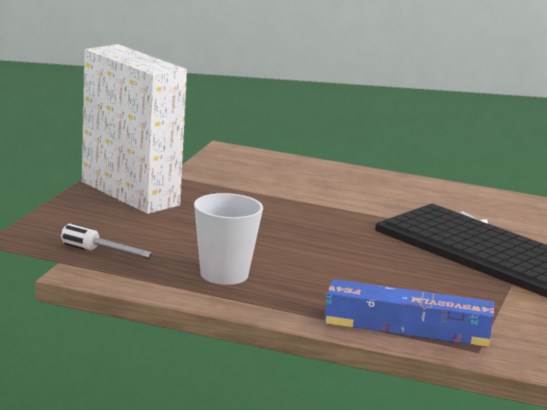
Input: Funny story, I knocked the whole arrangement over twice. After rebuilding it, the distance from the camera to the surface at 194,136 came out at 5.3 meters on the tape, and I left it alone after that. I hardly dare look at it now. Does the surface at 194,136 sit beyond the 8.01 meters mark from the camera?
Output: no
